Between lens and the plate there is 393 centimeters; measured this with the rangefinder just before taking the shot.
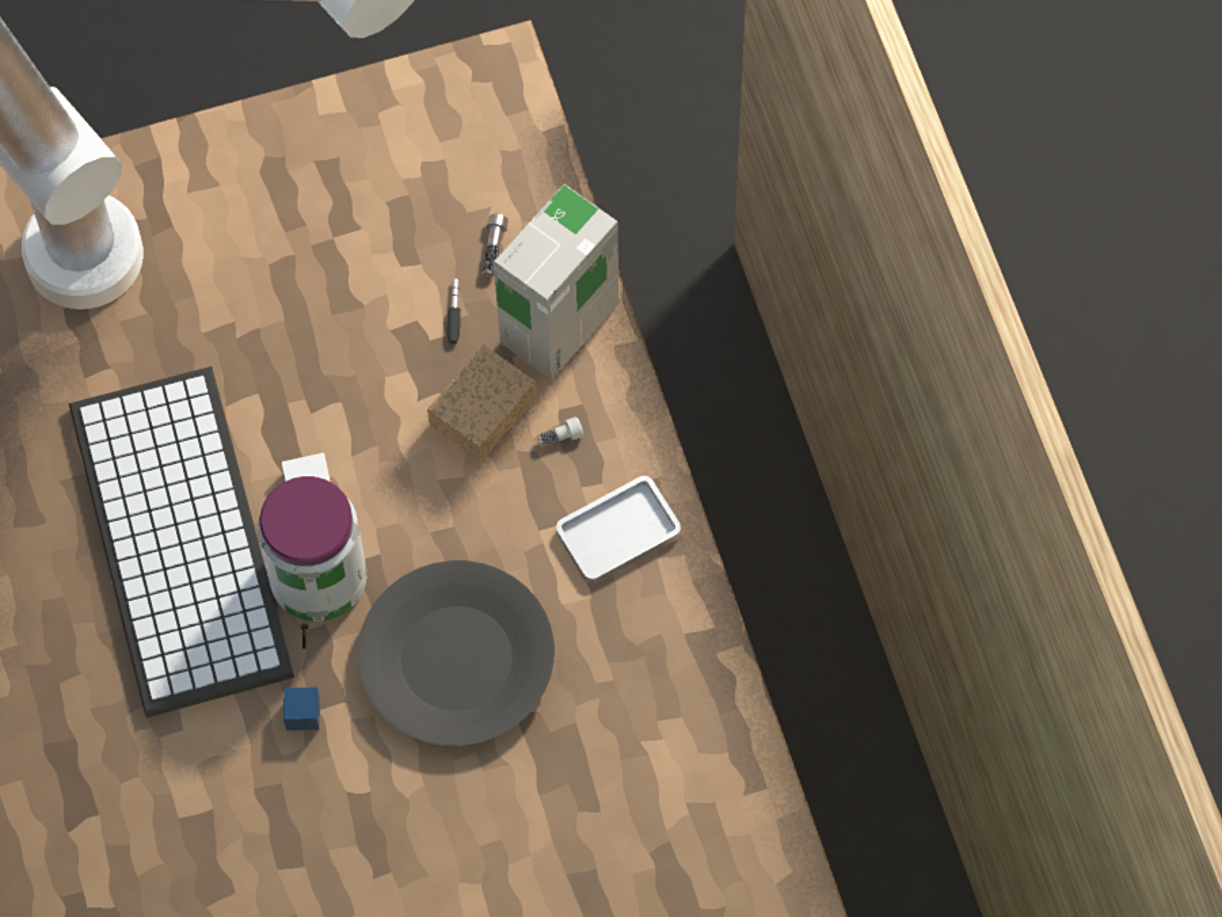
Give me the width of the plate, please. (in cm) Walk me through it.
Depth ≈ 393.0 cm (as stated)
Edge pixels: (358, 653), (554, 653)
Apparent size = 554 - 358 = 196 px
Focal length ≈ 3680 px
Actual size = depth · apparent size / focal length = 393.0 · 196 / 3680 = 20.9 cm
